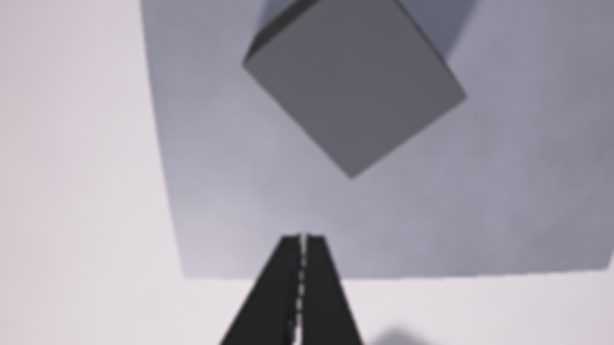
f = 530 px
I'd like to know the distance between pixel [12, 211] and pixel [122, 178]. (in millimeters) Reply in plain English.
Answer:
I get 90 millimeters.
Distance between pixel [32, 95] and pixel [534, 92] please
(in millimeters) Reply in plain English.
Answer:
Estimated: 273 millimeters.
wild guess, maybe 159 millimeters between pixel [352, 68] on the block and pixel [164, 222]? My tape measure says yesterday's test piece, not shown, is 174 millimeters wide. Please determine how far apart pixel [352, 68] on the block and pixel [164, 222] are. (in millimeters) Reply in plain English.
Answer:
The distance is about 160 millimeters.
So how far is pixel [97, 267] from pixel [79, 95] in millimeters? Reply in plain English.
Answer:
It's about 121 millimeters.
